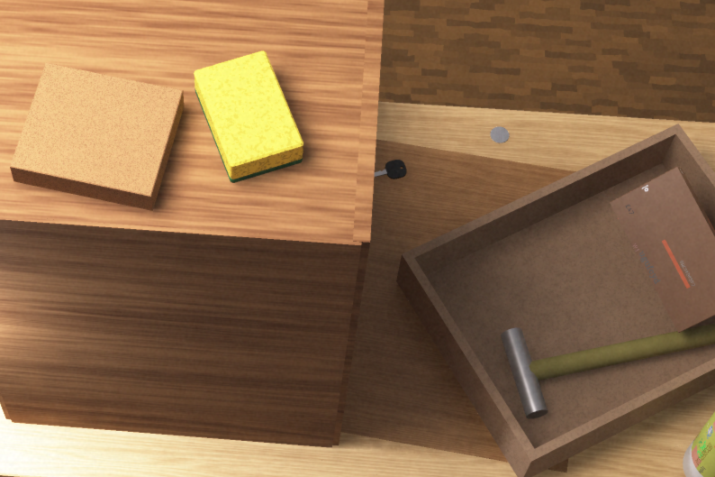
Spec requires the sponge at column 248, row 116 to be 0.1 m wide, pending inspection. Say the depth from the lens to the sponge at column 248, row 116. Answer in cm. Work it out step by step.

Real size ≈ 7.4 cm
Opposite edges: (211, 131), (286, 101)
Size in the image = √((286 − 211)² + (131 − 101)²) = 81 px
Focal length ≈ 1570 px
Distance from the camera = focal length × real size / size in the image = 1570 × 7.4 / 81 = 143.4 cm
